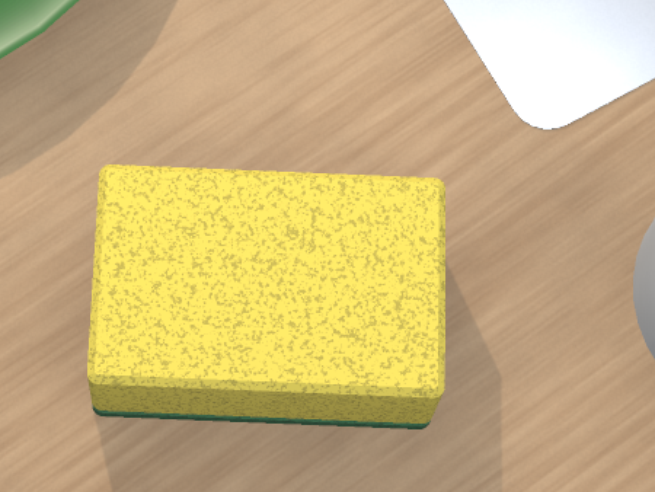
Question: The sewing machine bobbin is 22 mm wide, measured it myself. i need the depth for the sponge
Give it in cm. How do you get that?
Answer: True span ≈ 9.2 cm
Opposite edges: (92, 289), (444, 304)
Span in the image = sqrt((444 - 92)^2 + (304 - 289)^2) = 352 px
Focal length ≈ 2250 px
Depth = focal length * true span / span in the image = 2250 * 9.2 / 352 = 58.8 cm
